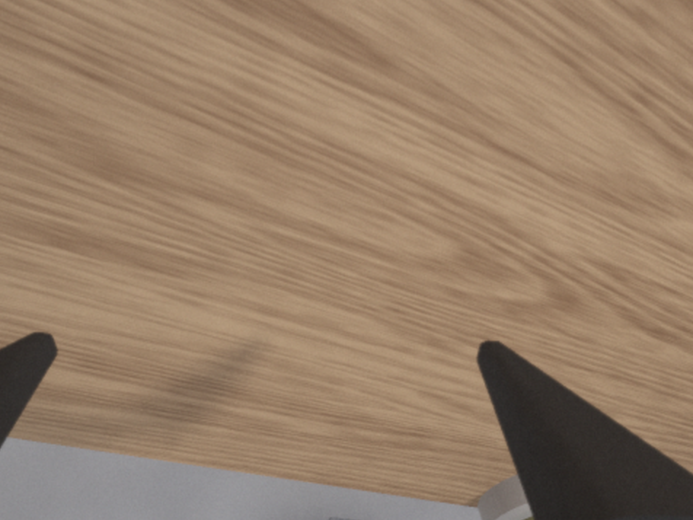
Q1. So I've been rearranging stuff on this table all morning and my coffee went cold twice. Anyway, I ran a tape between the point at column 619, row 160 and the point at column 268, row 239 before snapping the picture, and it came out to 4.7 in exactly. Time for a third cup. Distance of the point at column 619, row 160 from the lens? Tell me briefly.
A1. The camera is 6.3 in from the point at column 619, row 160.

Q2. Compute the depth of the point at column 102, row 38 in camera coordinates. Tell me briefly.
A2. It's 4.6 in away.

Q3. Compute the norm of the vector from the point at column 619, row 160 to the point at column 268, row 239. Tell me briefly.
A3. No need to estimate: it's 4.7 in.

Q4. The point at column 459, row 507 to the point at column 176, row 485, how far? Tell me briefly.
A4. It comes to 51.8 in.

